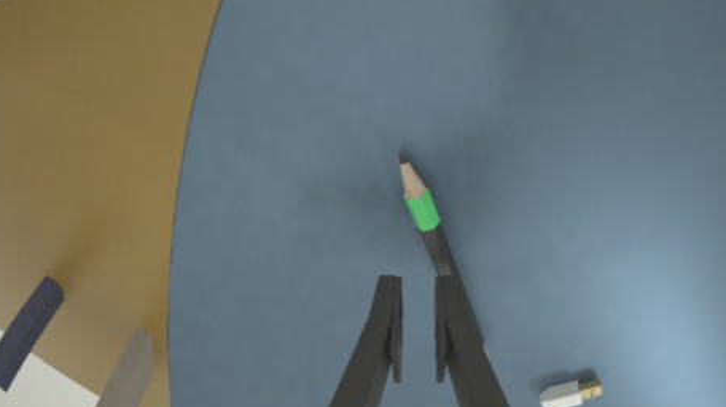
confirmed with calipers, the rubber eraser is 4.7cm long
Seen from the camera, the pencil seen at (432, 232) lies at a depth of 12.1cm.
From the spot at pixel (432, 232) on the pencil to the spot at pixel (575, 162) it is 4.9cm.
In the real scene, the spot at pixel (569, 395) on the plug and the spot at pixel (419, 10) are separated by 19.2cm, point to point.
